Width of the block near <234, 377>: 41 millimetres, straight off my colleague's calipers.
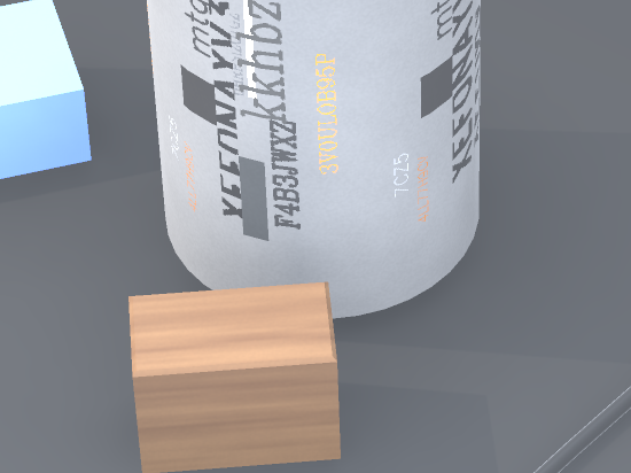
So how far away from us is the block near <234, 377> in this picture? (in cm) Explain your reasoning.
Physical size ≈ 4.1 cm (given)
Edges: (133, 385), (336, 369)
Size in the image = sqrt((336 - 133)^2 + (385 - 369)^2) = 204 px
Focal length ≈ 3220 px
Depth = focal length * physical size / size in the image = 3220 * 4.1 / 204 = 64.7 cm
